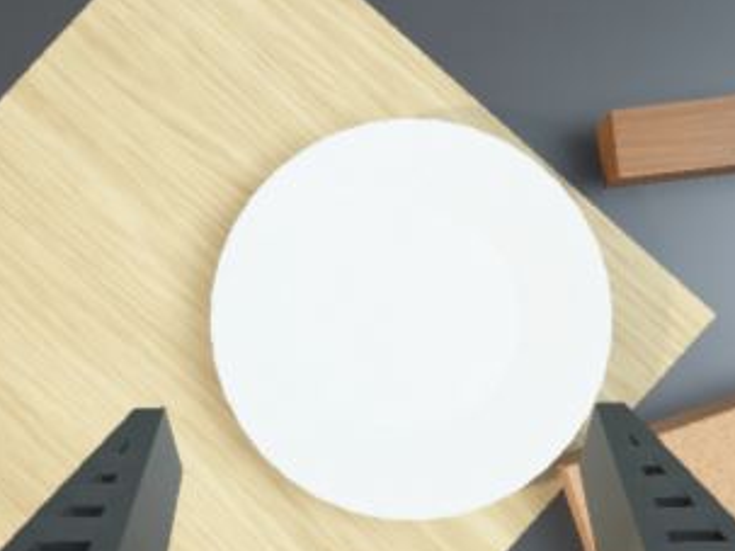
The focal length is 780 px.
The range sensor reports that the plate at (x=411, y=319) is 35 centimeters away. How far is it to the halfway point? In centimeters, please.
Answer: 17.5 centimeters
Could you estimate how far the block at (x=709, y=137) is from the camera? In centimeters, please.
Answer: Roughly 32.5 centimeters
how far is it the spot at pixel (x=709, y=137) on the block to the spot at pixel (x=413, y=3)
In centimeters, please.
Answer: Roughly 14.6 centimeters
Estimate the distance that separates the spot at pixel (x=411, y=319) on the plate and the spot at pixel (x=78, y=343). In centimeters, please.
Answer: Roughly 15.2 centimeters
